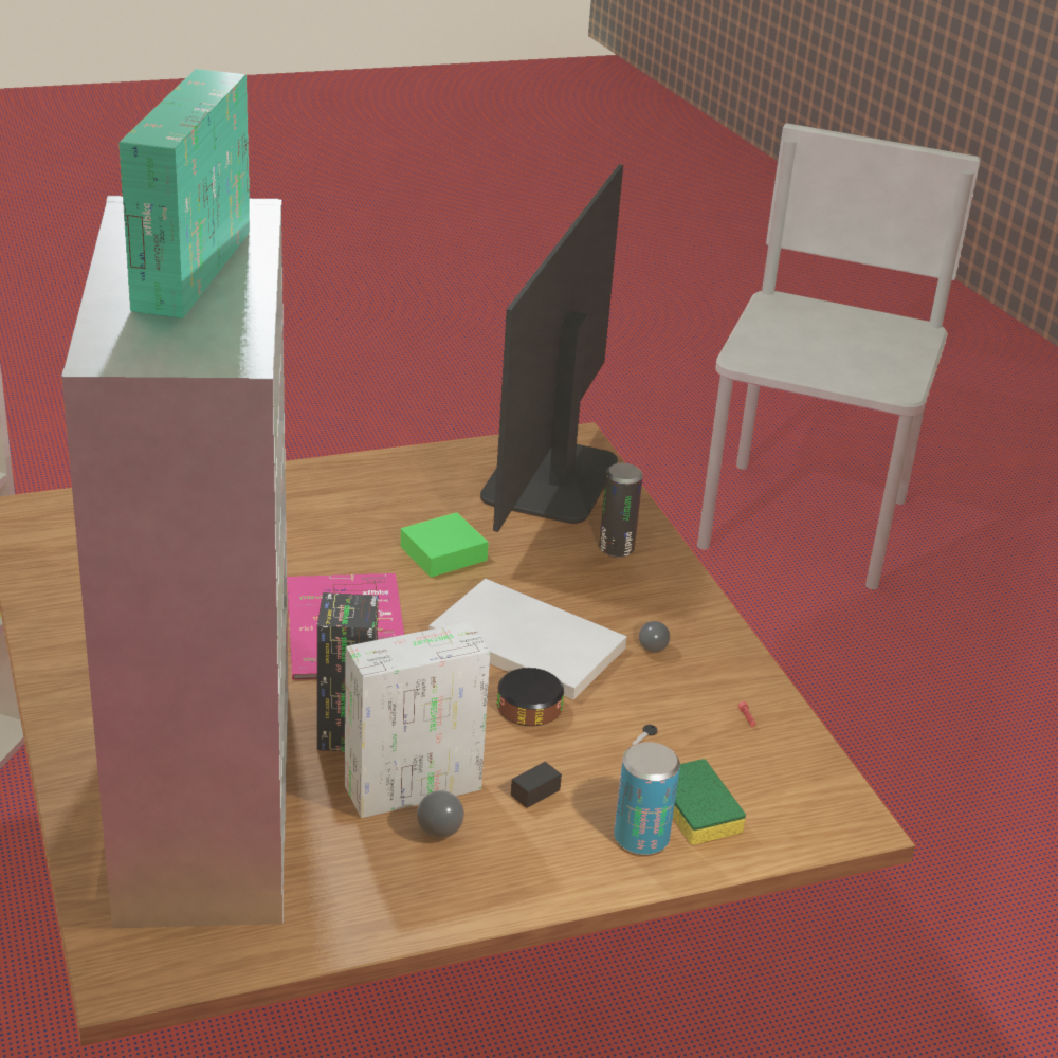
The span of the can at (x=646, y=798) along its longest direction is 0.13 m.
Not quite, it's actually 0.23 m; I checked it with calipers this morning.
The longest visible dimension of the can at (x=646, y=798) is 0.23 m.
